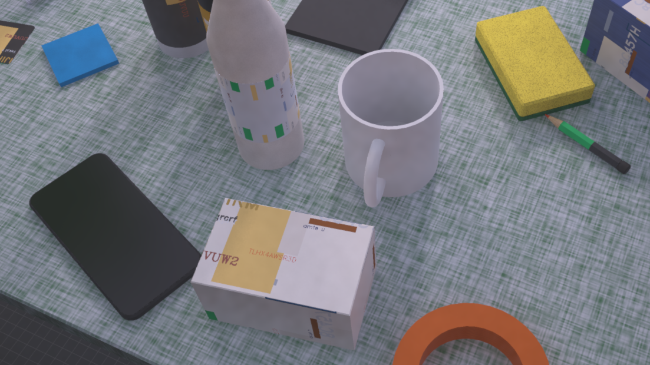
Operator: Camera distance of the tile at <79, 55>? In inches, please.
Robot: Close to 29.3 inches.
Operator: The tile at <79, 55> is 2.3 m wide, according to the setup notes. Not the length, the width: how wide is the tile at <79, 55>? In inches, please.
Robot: Roughly 2.3 inches. The 2.3 m figure must have the wrong number or unit.
